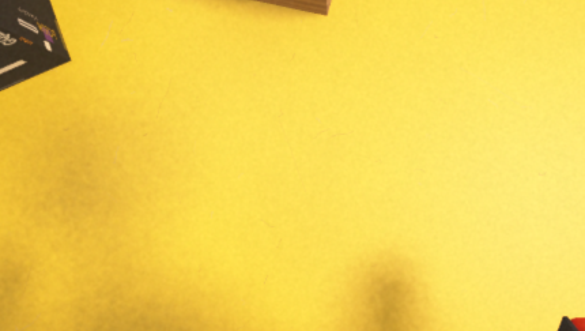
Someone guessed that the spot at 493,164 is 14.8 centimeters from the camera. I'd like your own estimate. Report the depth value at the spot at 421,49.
19.6 centimeters.
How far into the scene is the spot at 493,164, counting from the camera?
19.4 centimeters.
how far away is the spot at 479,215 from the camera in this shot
19.3 centimeters.
